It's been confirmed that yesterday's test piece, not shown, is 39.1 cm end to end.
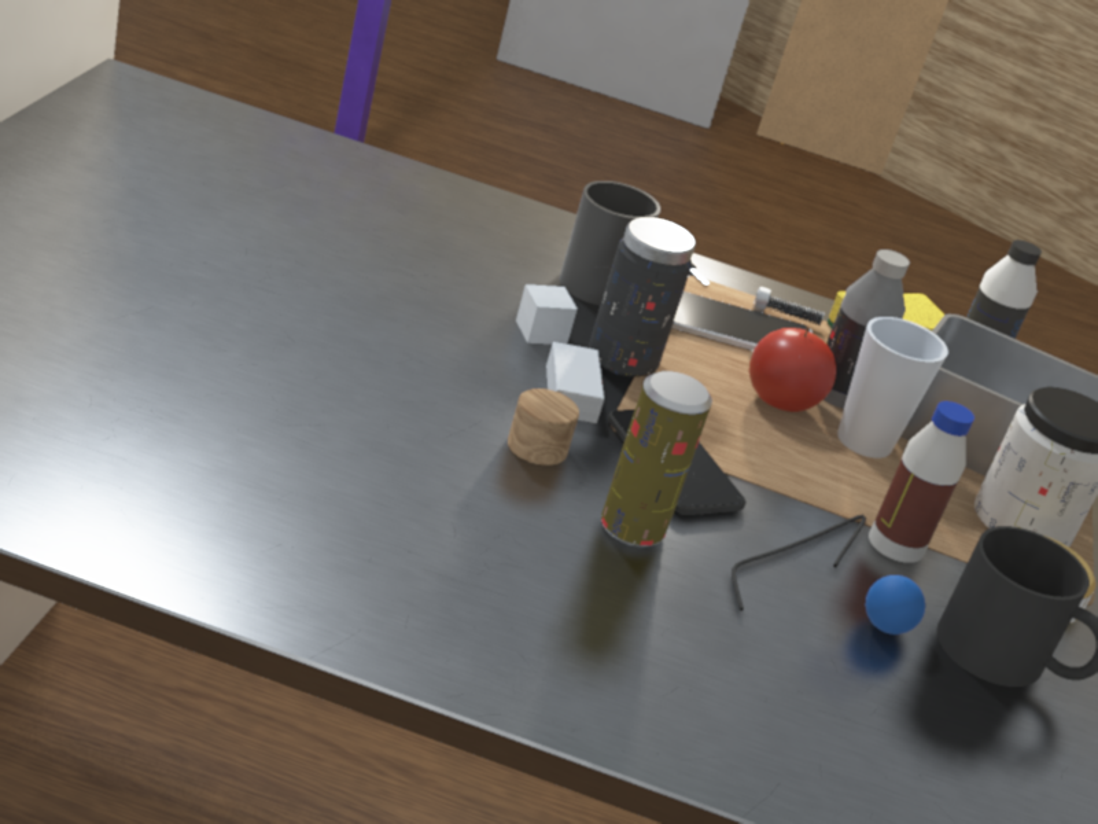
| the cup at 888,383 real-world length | 12.7 cm |
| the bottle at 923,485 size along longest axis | 14 cm |
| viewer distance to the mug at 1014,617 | 116.3 cm |
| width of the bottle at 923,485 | 4.6 cm |
